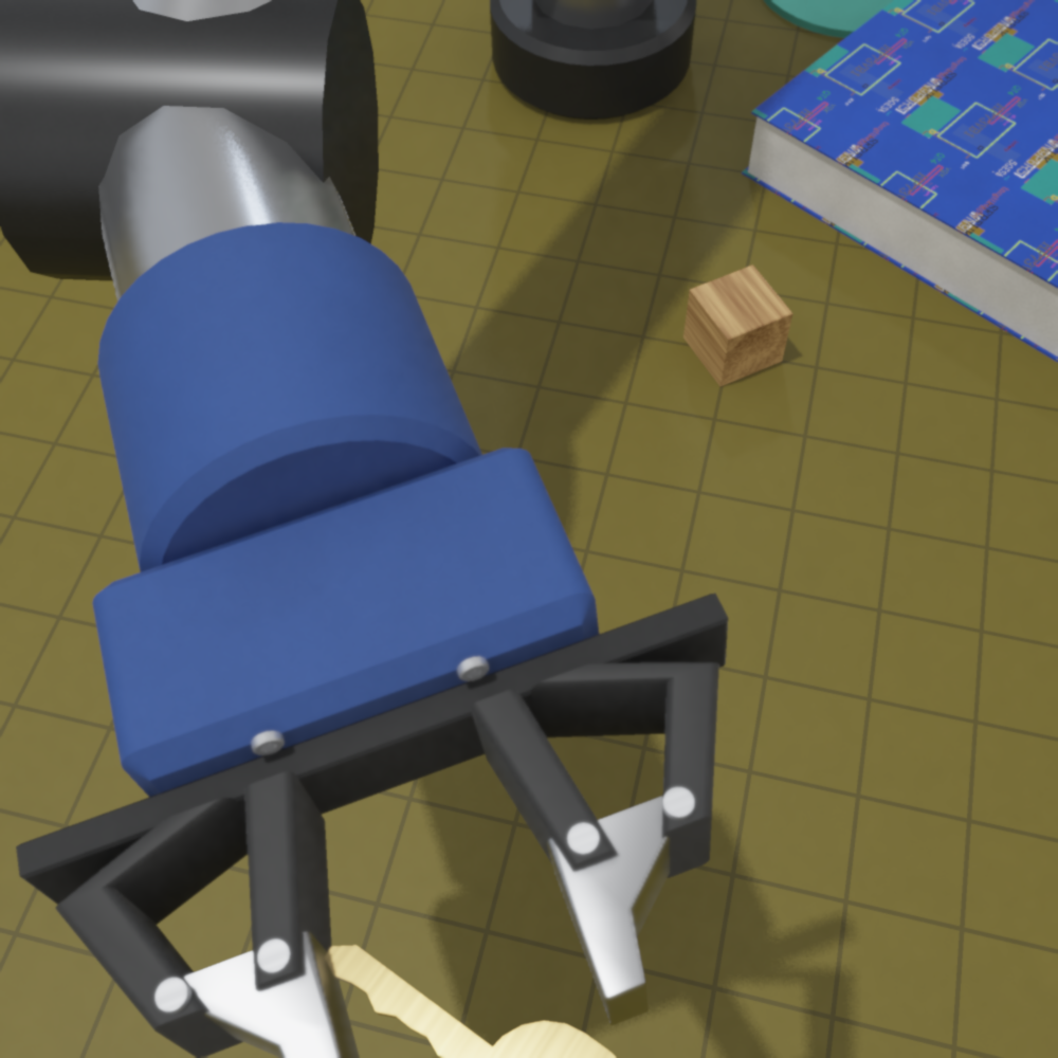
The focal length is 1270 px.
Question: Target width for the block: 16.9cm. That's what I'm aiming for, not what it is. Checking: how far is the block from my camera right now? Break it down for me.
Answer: True span ≈ 4.0 cm
Opposite edges: (689, 344), (785, 304)
Apparent span = √((785 − 689)² + (344 − 304)²) = 104 px
Distance from the camera = focal length × true span / apparent span = 1270 × 4.0 / 104 = 48.8 cm
